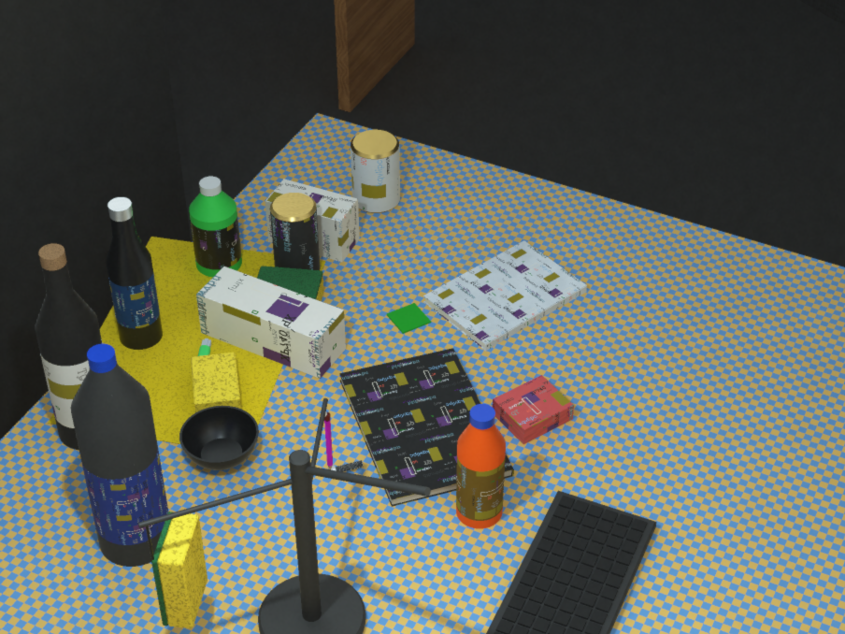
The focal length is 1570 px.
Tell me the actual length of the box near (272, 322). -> ~0.21 metres
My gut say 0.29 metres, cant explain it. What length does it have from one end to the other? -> ~0.21 metres
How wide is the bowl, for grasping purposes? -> ~0.1 metres
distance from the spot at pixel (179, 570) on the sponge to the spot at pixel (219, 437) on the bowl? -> ~0.41 metres
